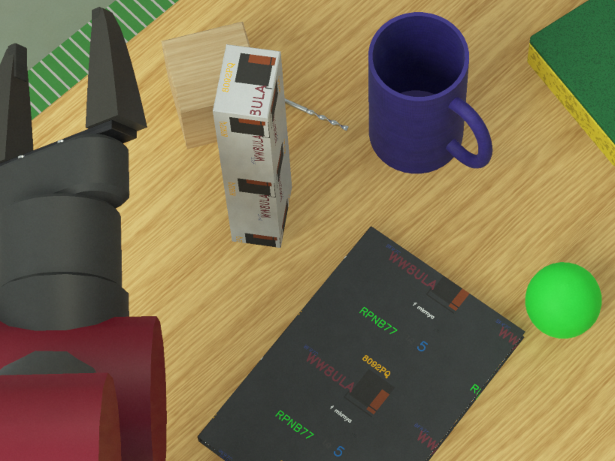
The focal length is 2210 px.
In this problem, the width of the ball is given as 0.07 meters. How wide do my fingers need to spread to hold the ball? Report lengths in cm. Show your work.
True size = 7.0 cm (from the question)
So the width is 7.0 cm.
